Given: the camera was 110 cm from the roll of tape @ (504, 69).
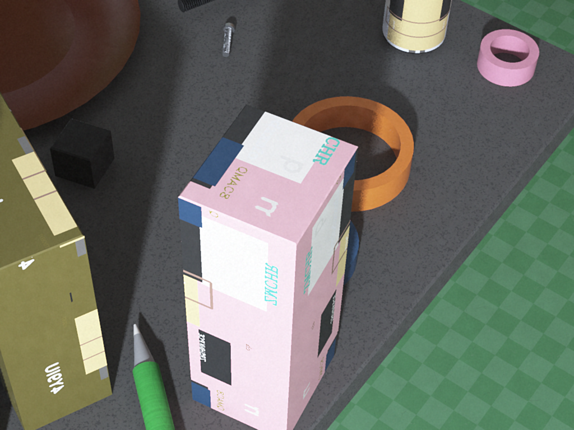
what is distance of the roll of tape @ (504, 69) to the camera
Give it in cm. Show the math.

Distance ≈ 110.0 cm (given)
Answer: 110.0 cm
